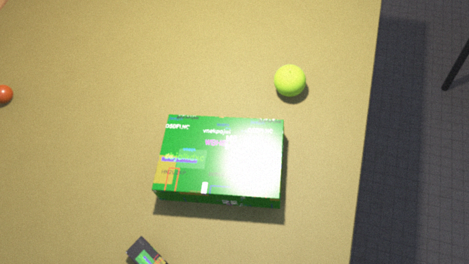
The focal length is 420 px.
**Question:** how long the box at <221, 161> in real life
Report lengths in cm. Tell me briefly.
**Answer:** Roughly 23.3cm at its longest.

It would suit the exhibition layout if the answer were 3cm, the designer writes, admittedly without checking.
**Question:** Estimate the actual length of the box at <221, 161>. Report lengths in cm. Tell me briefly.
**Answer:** Probably 23.3cm.

